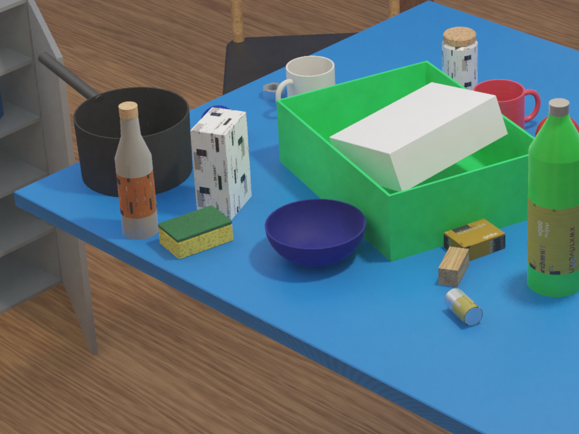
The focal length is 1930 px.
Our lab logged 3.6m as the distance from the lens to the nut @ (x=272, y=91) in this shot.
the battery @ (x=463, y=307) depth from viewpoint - 2.9m
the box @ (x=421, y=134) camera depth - 3.11m
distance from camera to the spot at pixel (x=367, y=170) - 3.18m
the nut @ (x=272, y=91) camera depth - 3.6m
